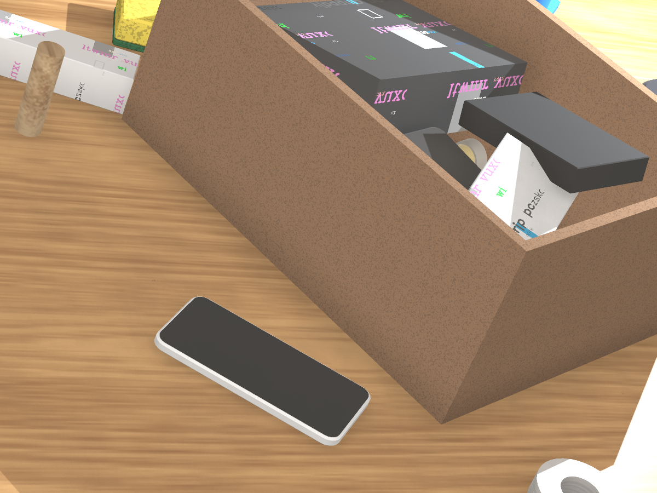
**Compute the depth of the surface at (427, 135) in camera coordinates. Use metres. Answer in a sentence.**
The distance between the lens and the surface at (427, 135) is 1.63 m.

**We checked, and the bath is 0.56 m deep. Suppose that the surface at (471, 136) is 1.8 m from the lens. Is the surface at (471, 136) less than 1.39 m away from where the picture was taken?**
Nope

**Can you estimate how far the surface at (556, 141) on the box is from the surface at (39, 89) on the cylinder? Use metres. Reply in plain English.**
Straight-line distance, the surface at (39, 89) on the cylinder to the surface at (556, 141) on the box: 0.41 m.

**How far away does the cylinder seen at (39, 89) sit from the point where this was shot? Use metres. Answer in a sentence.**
The camera depth at the cylinder seen at (39, 89) is 1.59 m.

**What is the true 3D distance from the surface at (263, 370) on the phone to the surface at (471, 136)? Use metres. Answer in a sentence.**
The surface at (263, 370) on the phone and the surface at (471, 136) are 0.42 m apart.

